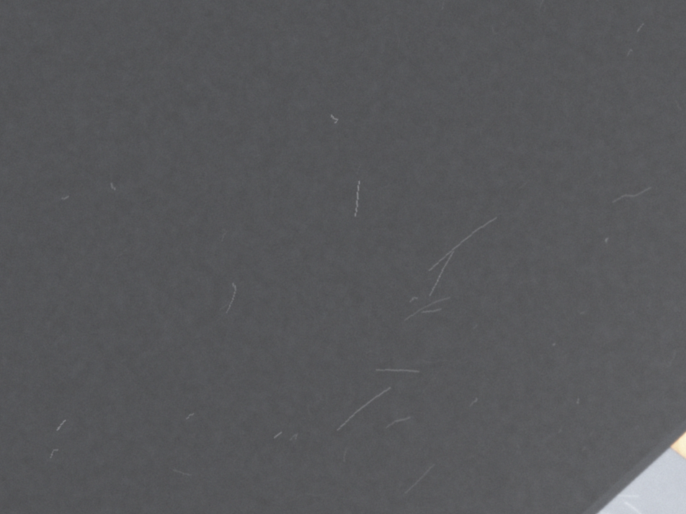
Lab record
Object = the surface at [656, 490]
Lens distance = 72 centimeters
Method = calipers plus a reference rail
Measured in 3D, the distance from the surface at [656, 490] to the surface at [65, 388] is 48.5 centimeters.
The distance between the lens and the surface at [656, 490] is 72 centimeters.
